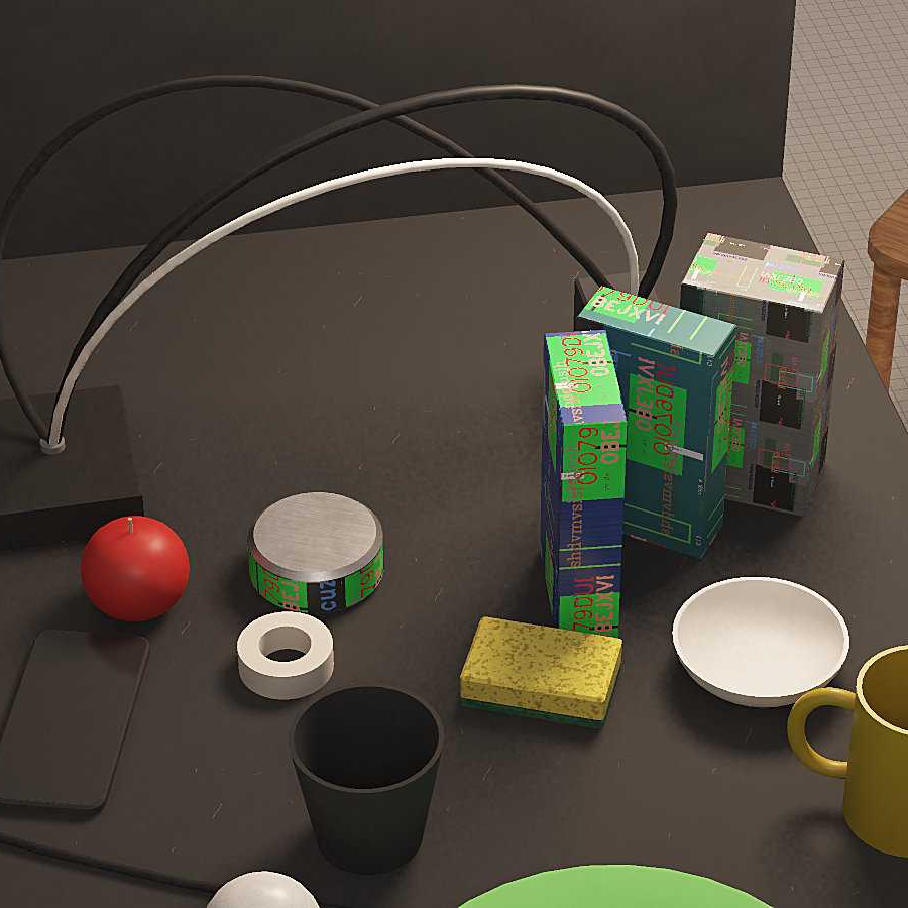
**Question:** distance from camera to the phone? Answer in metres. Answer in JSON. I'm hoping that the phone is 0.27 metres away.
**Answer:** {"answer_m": 1.71}

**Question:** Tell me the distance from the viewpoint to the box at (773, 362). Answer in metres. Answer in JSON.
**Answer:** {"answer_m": 1.81}

